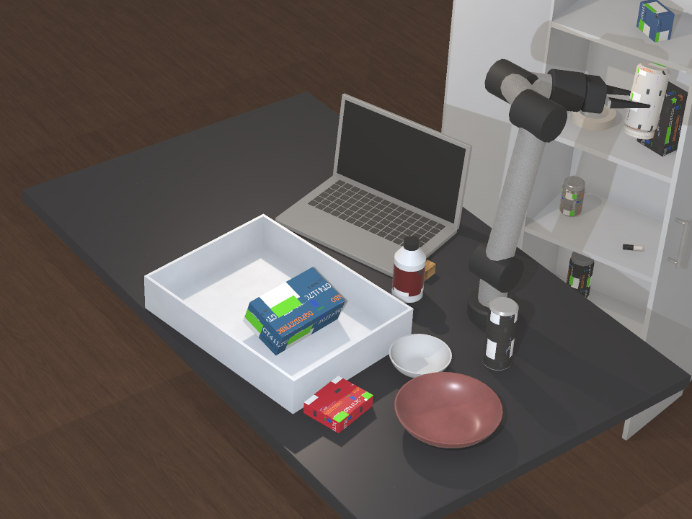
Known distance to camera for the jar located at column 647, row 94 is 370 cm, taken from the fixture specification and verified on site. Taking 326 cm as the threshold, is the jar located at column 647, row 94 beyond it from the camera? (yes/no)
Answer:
yes
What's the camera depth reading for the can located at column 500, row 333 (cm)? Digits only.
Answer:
349
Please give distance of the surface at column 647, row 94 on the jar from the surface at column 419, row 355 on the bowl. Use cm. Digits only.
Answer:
77
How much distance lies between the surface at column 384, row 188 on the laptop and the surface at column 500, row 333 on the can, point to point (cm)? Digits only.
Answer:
67
